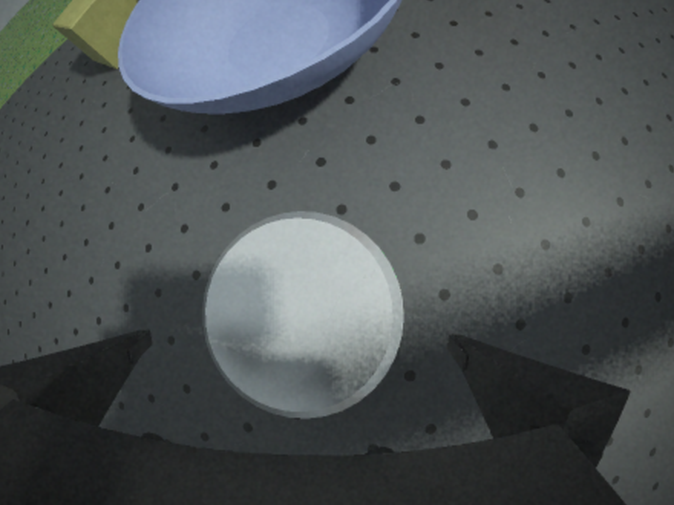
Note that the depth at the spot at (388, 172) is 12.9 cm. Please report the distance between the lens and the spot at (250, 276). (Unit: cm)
10.3 cm
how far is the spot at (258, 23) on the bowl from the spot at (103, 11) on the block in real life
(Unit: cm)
10.4 cm
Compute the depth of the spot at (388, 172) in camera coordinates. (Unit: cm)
12.9 cm
